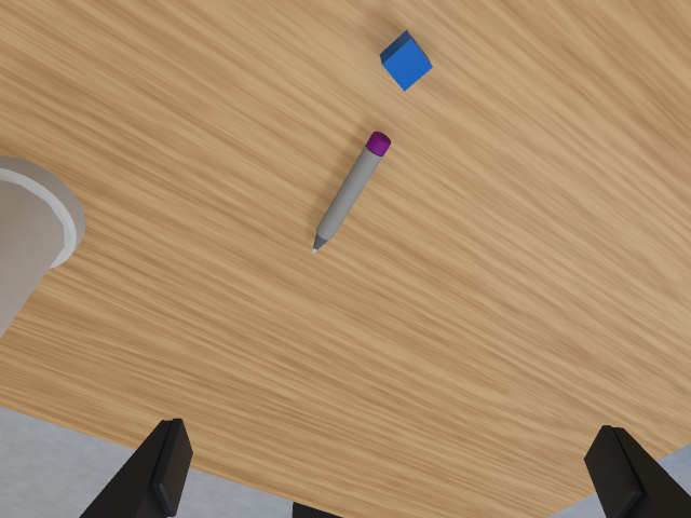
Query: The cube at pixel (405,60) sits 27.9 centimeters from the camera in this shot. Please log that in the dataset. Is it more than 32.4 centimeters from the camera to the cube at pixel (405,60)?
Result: No
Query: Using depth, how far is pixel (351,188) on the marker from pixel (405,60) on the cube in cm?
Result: Straight line: 9 centimeters.
